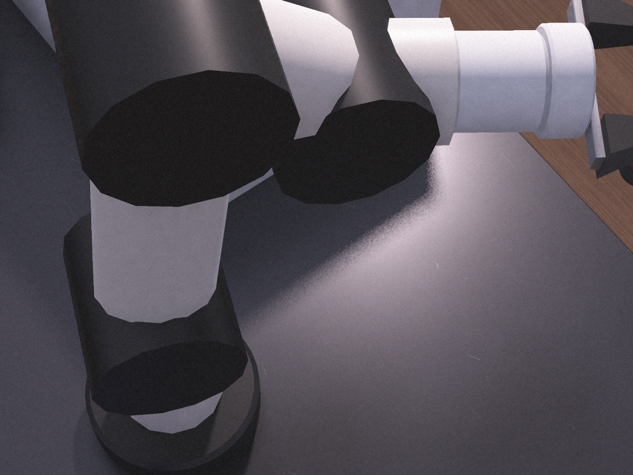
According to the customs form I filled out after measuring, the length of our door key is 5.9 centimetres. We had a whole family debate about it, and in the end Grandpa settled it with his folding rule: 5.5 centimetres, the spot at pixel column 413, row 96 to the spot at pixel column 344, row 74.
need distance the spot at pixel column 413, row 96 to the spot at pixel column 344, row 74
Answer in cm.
5.5

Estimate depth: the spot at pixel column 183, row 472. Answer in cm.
106.5

